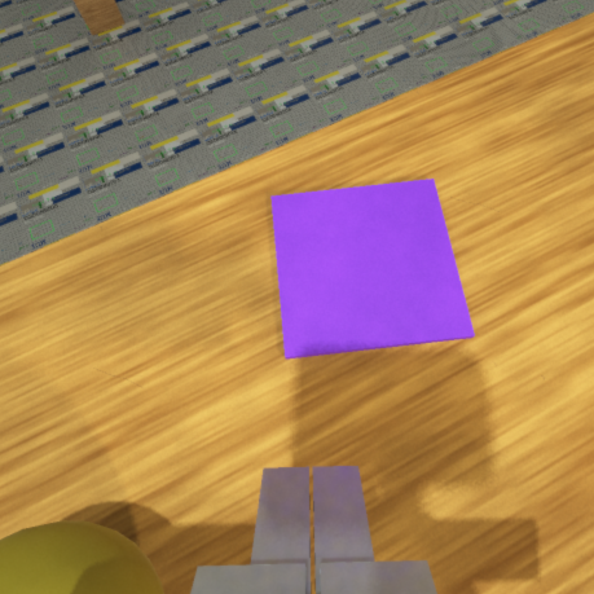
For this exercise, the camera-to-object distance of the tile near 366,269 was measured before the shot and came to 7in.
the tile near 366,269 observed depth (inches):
7
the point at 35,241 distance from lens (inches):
39
